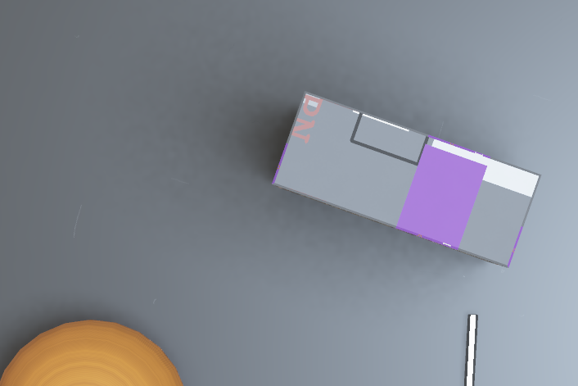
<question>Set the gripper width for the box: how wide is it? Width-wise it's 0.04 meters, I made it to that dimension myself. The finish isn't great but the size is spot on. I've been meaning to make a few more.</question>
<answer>0.04 meters</answer>
